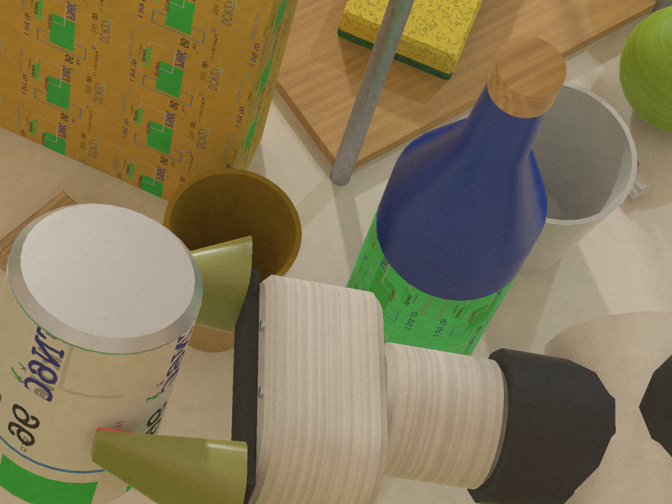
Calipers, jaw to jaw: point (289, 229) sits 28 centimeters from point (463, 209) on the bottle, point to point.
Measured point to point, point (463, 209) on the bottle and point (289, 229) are 28 centimeters apart.
